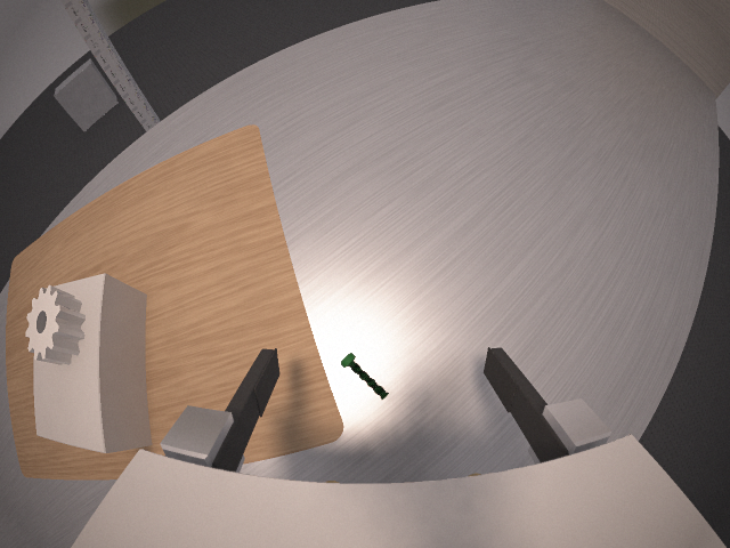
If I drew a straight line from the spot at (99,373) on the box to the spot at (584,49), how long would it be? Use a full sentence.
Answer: The segment joining the spot at (99,373) on the box and the spot at (584,49) has a length of 684 mm.
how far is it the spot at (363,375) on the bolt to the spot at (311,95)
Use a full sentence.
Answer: The segment joining the spot at (363,375) on the bolt and the spot at (311,95) has a length of 244 mm.
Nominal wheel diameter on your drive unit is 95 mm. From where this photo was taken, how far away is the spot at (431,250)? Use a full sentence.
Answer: The camera is separated from the spot at (431,250) by 199 mm.
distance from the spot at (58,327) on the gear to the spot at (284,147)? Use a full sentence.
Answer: The straight-line distance between the spot at (58,327) on the gear and the spot at (284,147) is 207 mm.
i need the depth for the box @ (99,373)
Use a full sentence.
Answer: The box @ (99,373) has a depth from the camera of 126 mm.
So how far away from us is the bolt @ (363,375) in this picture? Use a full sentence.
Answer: The camera depth at the bolt @ (363,375) is 167 mm.
